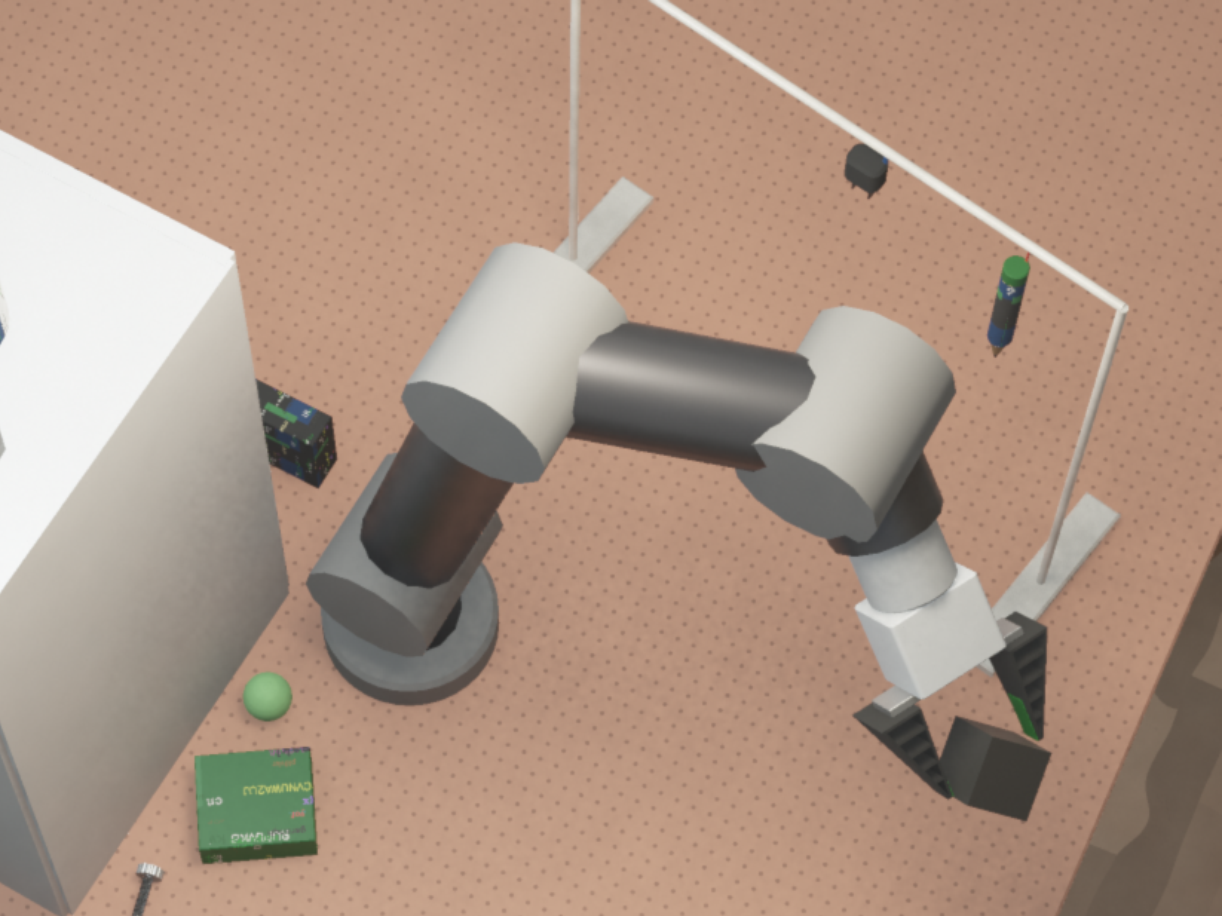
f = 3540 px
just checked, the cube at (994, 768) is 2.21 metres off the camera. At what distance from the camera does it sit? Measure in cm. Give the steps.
Distance from the camera ≈ 221.0 cm, as given
No estimate is needed, so the answer is 221.0 cm.
